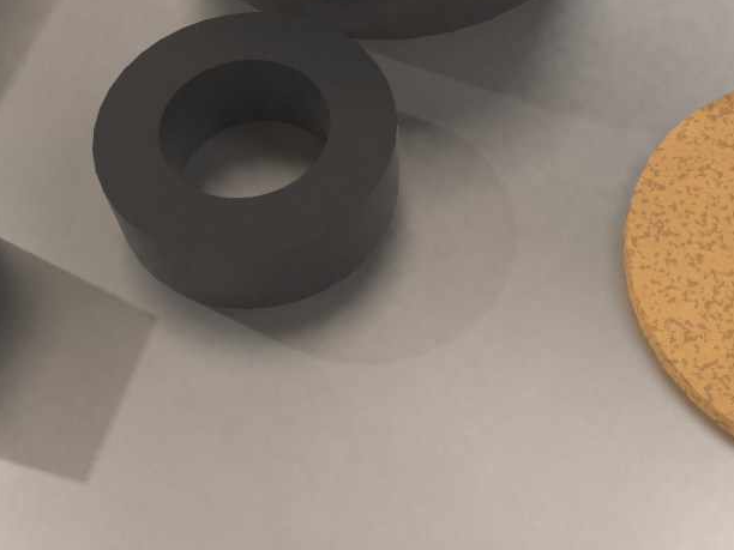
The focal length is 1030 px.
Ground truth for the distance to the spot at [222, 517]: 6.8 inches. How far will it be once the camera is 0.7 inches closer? 6.1 inches
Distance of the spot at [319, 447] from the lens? 7 inches
